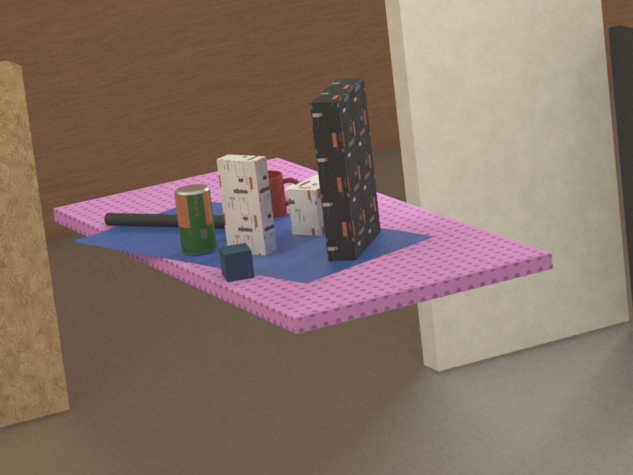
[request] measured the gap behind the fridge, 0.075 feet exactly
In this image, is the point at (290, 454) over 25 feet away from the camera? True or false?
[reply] False.
